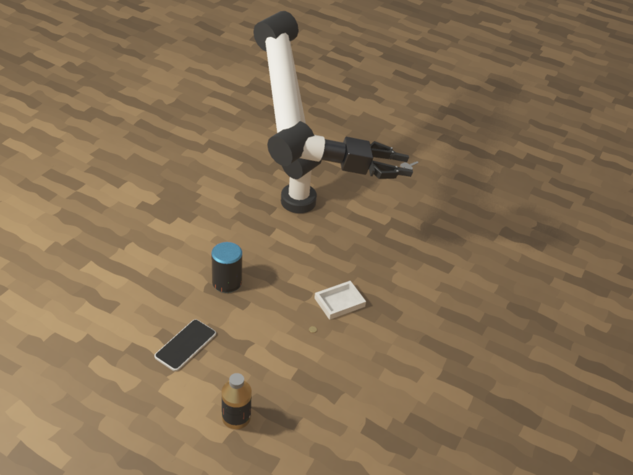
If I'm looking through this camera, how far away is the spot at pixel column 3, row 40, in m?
2.78
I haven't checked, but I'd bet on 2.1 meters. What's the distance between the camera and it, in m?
2.78
